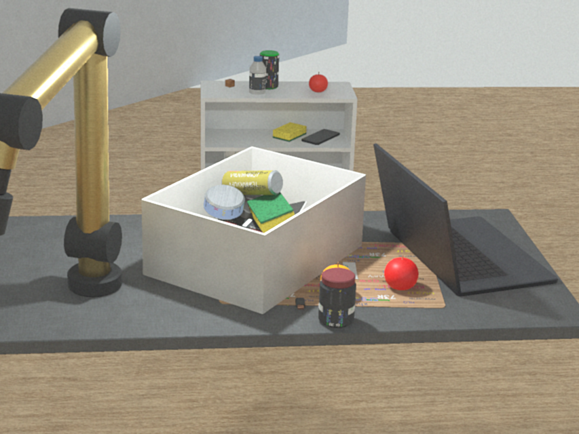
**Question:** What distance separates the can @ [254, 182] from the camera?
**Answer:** It's roughly 8 ft from the lens.

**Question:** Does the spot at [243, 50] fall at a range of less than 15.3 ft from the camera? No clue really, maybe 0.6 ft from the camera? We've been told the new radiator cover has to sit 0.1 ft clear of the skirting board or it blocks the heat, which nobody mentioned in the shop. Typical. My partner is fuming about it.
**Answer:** No.

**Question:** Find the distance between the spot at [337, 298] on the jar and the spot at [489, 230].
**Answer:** I'd say 2 ft.

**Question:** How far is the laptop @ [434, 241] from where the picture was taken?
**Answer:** 7.8 ft.

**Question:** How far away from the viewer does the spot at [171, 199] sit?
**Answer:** Depth: 7.9 ft.

